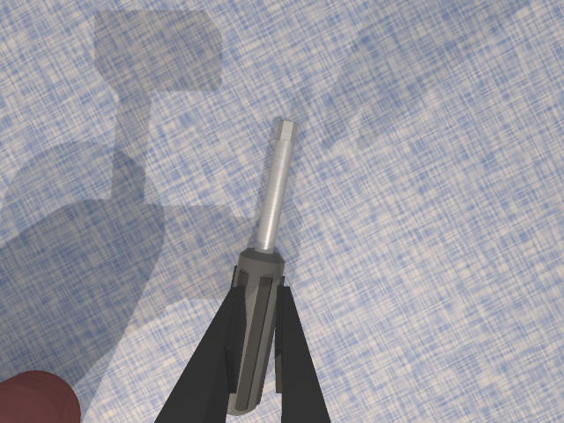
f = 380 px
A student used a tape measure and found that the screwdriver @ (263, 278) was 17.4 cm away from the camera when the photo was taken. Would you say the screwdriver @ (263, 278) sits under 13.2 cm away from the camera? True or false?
false
